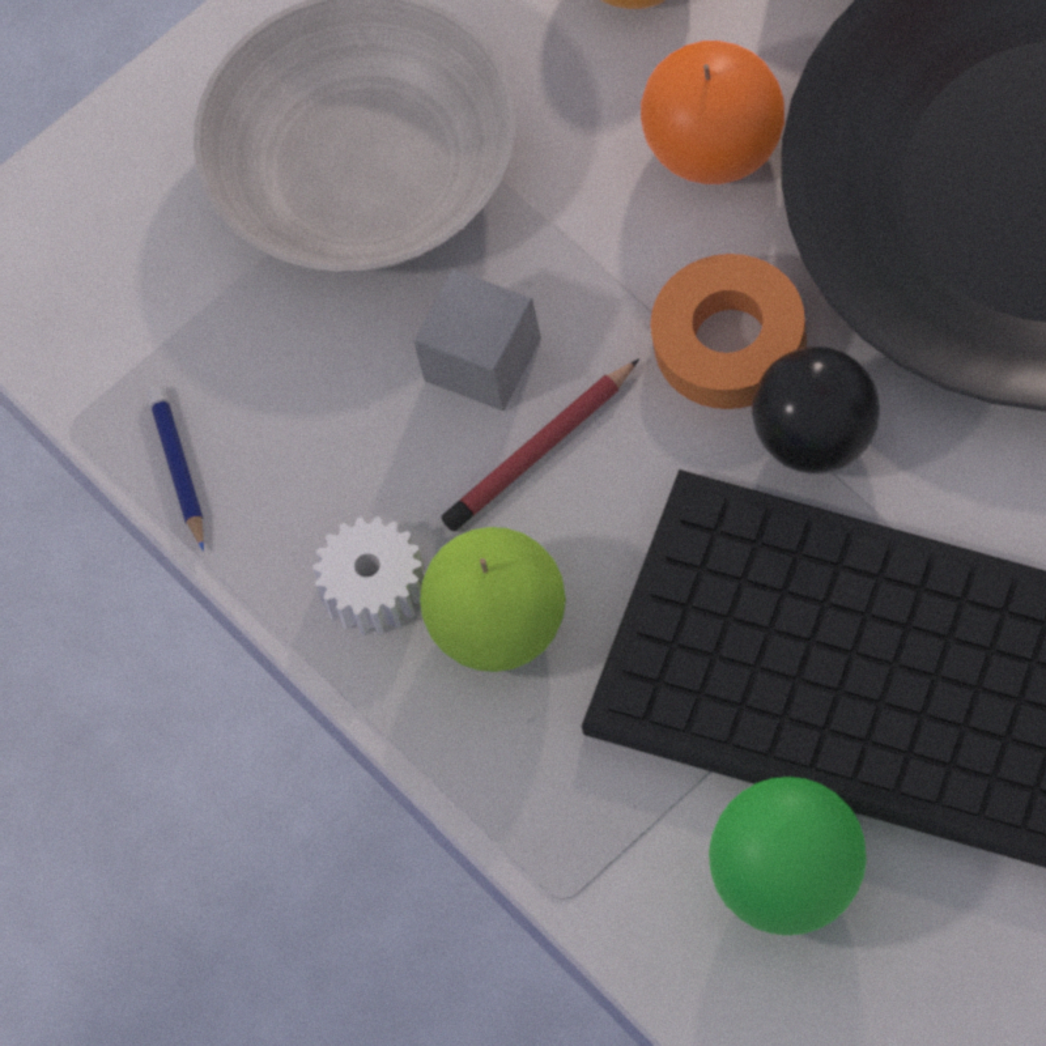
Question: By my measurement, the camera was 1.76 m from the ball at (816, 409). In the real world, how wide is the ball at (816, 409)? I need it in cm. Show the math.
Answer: Depth ≈ 176.0 cm (as stated)
Edges: (752, 410), (879, 410)
Span in pixels = 879 − 752 = 127 px
Focal length ≈ 4910 px
True span = depth × span in pixels ÷ focal length = 176.0 × 127 ÷ 4910 = 4.6 cm
